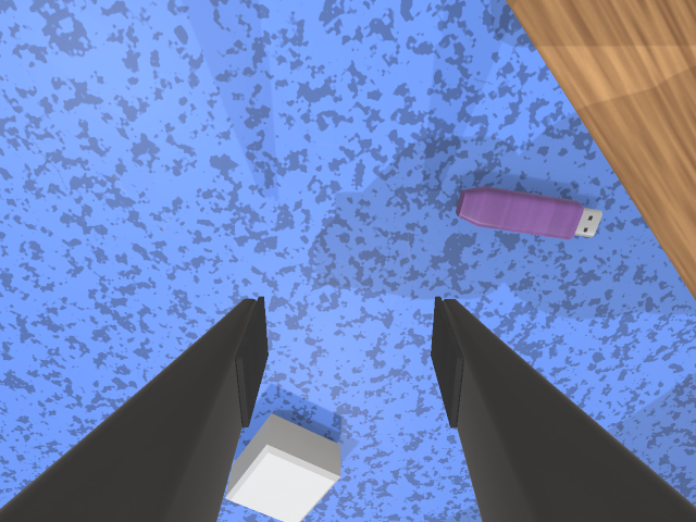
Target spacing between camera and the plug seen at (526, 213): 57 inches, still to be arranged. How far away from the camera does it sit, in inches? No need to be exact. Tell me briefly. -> It's about 5 inches away.
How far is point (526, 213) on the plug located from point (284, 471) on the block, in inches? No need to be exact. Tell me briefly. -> ~4 inches
